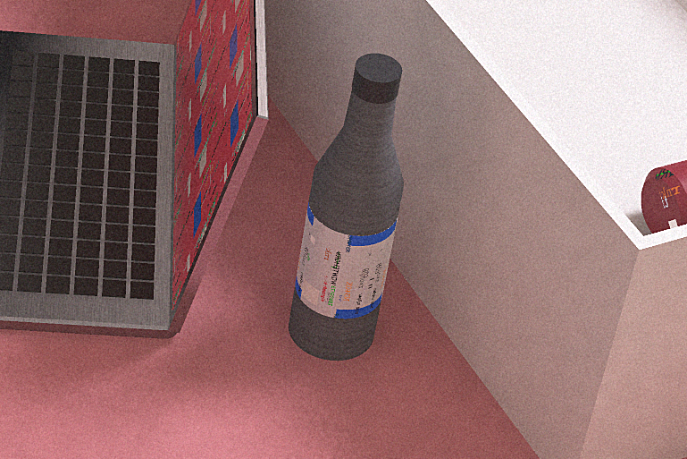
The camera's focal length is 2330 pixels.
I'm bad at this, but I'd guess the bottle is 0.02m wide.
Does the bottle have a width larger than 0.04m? yes
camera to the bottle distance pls 1.51m
